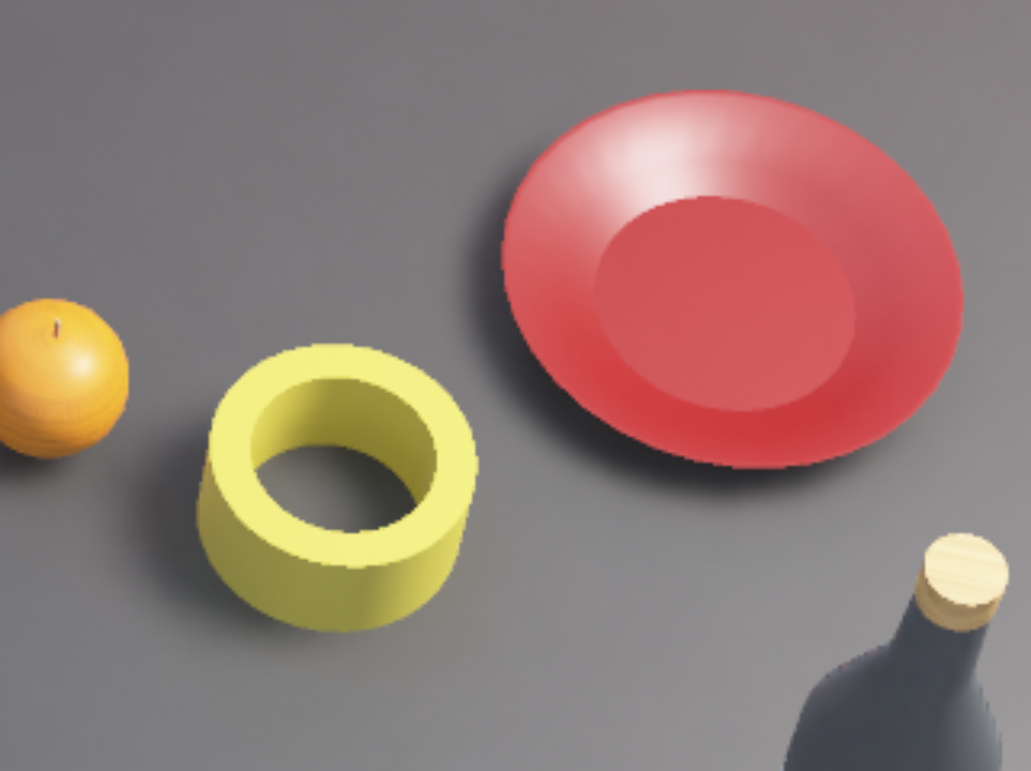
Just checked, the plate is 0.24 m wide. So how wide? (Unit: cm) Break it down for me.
Physical size ≈ 24.0 cm (from the question)
No estimate is needed, so the answer is 24.0 cm.
